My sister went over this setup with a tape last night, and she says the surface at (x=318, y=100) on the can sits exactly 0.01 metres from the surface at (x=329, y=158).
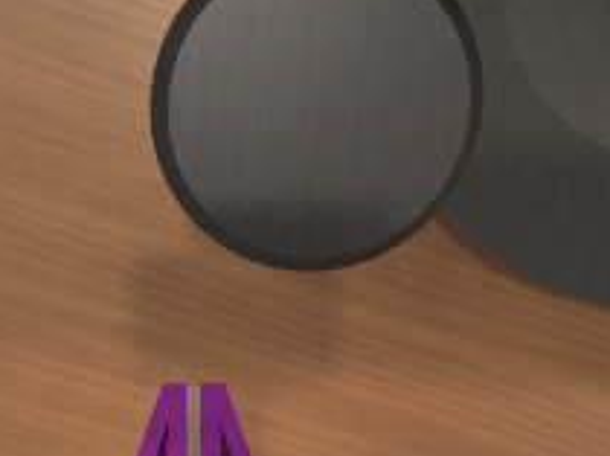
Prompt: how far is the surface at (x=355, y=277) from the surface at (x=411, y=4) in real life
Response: ~0.13 metres

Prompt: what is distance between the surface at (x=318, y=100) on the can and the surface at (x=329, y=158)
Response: 0.01 metres

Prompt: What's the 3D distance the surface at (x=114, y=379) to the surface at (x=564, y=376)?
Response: ~0.17 metres

